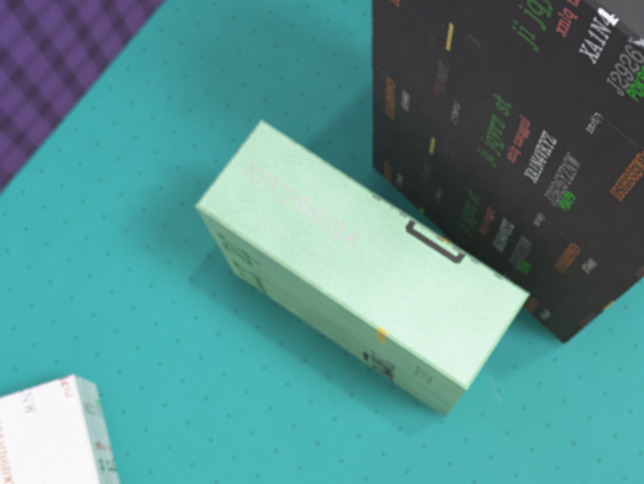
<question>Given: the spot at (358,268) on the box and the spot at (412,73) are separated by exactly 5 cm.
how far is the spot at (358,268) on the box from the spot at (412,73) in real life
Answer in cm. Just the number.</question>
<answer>5</answer>
